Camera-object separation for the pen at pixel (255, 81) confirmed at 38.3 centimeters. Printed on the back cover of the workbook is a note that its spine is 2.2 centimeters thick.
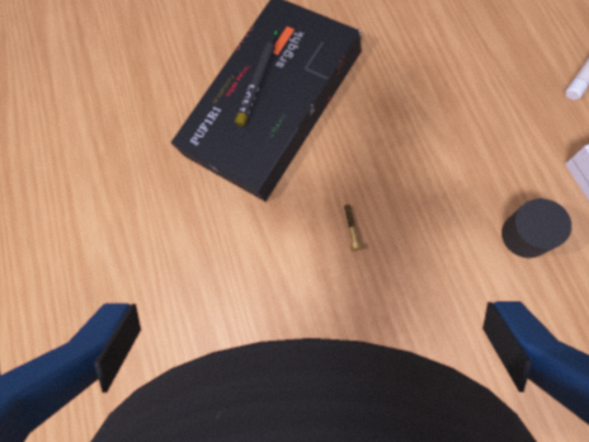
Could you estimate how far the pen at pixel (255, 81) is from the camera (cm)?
38.3 centimeters
